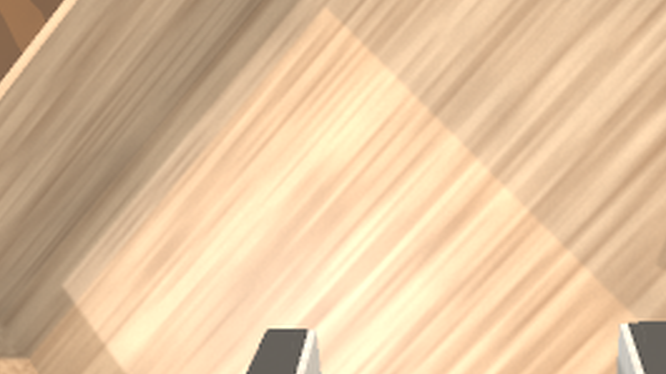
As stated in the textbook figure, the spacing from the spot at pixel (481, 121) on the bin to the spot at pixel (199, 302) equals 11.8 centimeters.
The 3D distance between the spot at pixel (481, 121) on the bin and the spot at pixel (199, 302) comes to 11.8 centimeters.
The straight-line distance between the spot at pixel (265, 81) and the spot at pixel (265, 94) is 0.4 centimeters.
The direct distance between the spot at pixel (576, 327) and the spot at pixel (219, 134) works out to 13.8 centimeters.
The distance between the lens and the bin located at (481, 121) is 23.3 centimeters.
